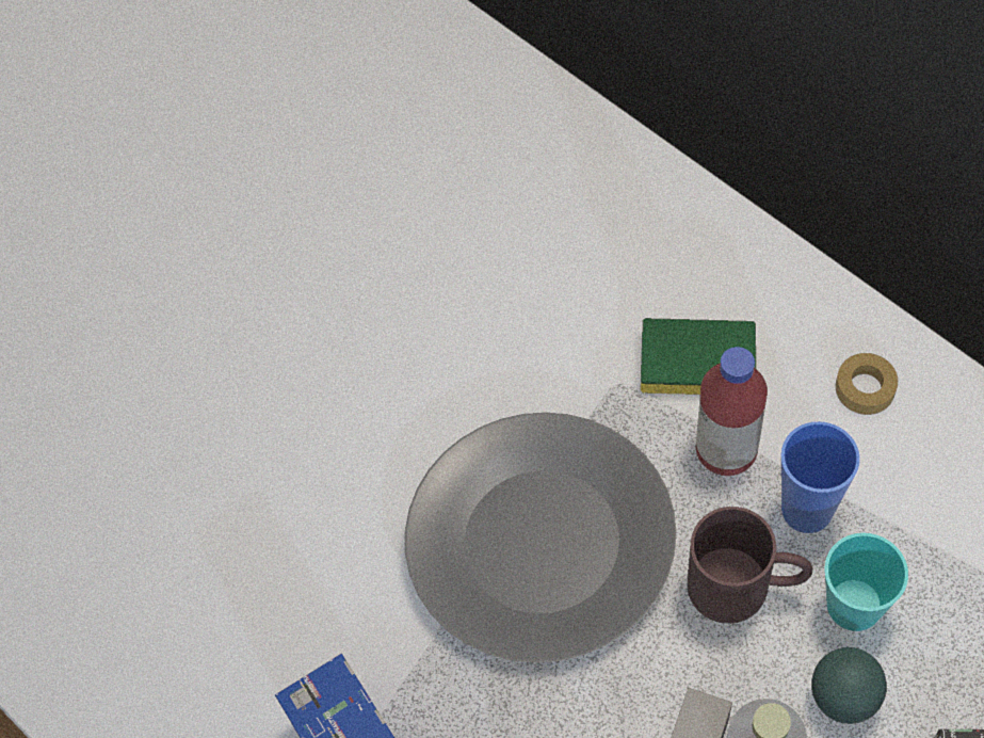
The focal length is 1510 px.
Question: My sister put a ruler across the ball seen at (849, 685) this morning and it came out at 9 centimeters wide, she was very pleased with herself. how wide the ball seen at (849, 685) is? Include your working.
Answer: Real size ≈ 9.0 cm, as given
So the width is 9.0 cm.
